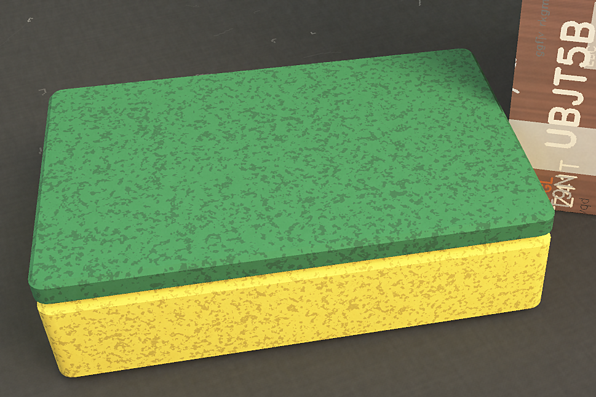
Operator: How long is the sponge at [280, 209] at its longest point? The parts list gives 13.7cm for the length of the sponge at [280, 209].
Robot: 13.7cm
